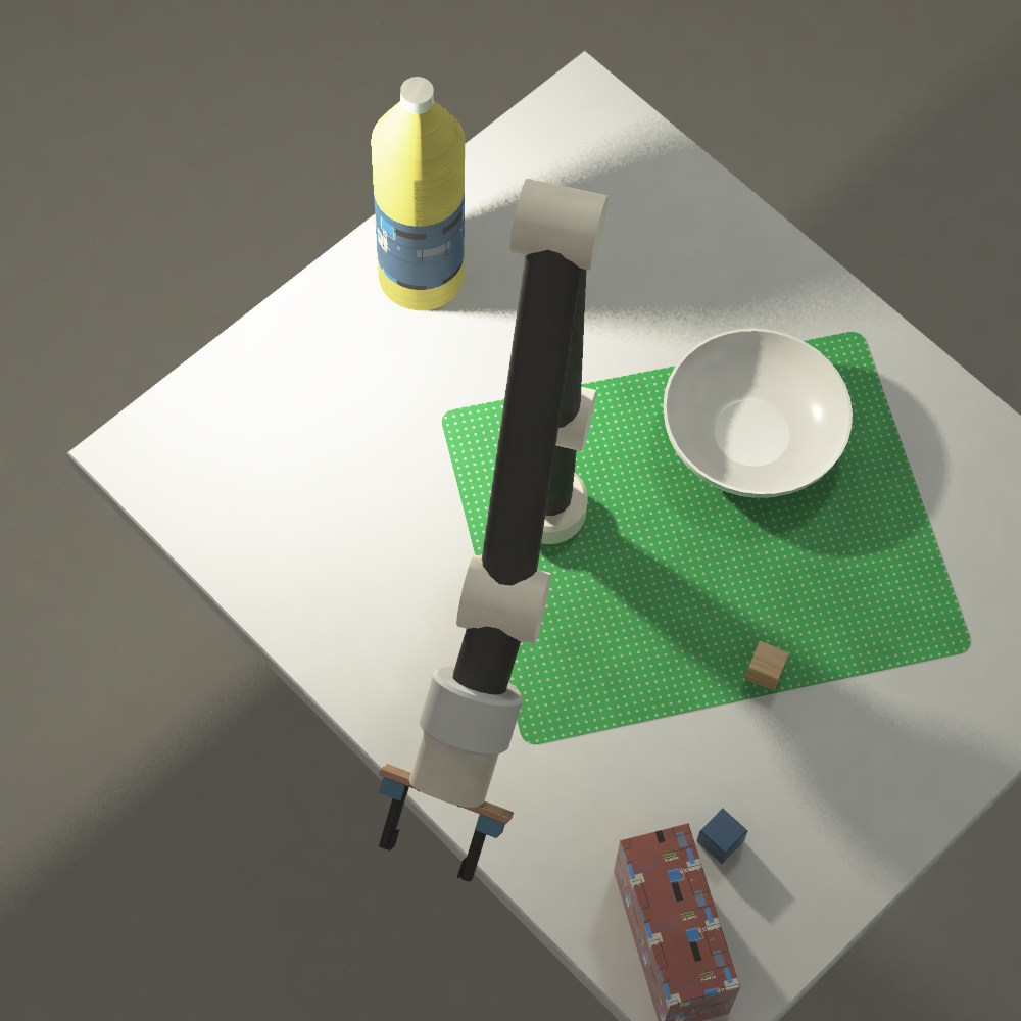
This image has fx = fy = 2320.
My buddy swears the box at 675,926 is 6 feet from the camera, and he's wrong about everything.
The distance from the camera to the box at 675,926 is 7 feet.
